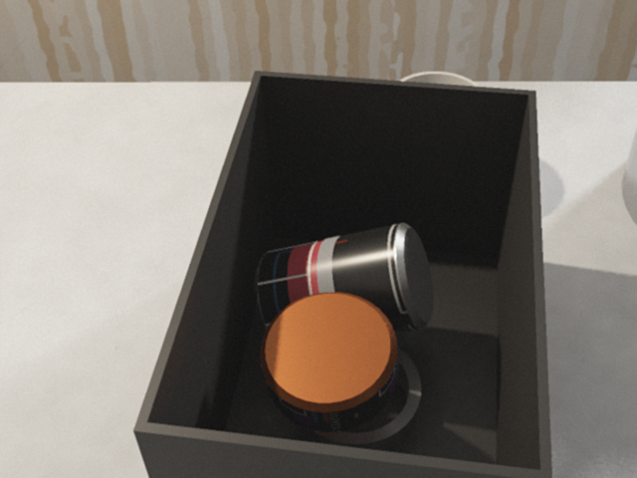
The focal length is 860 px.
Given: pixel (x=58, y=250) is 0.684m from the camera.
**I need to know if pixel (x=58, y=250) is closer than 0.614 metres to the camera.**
No.

